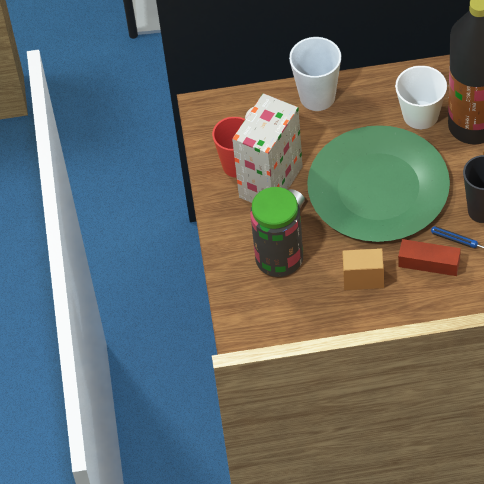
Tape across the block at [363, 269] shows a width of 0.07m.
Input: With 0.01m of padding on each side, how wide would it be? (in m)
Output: 0.09m
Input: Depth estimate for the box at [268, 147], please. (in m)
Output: 3.67m
